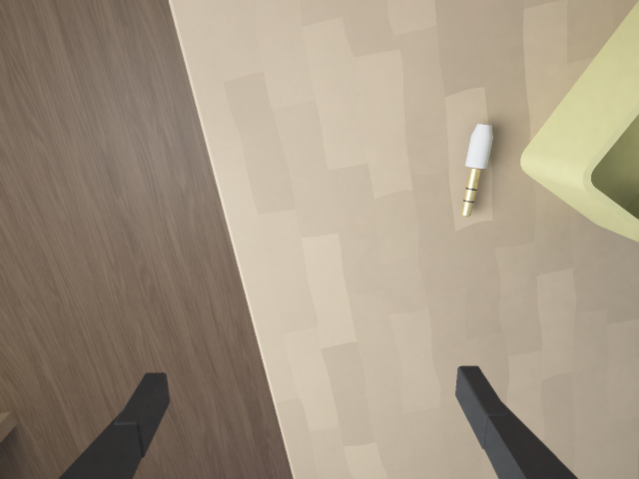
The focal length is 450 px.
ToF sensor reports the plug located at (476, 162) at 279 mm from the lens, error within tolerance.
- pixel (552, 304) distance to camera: 325 mm.
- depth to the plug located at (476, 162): 279 mm.
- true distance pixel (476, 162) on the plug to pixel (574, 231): 93 mm.
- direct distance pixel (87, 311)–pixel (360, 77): 1282 mm.
